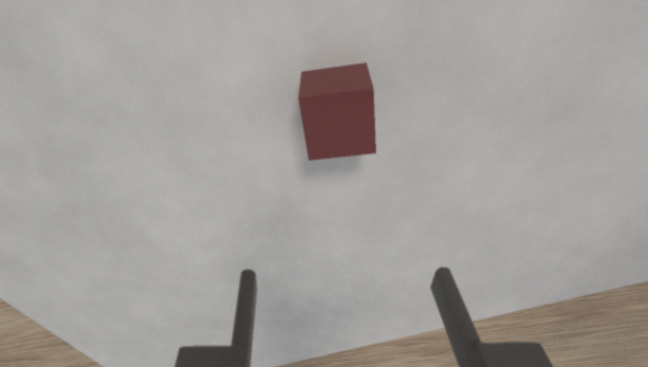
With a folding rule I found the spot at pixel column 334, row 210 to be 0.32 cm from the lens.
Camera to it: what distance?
Roughly 27.6 cm. The 0.32 cm figure must have the wrong number or unit.
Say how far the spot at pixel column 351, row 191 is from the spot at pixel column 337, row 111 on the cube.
8.6 cm.
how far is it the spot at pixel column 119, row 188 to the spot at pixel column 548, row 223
30.5 cm.
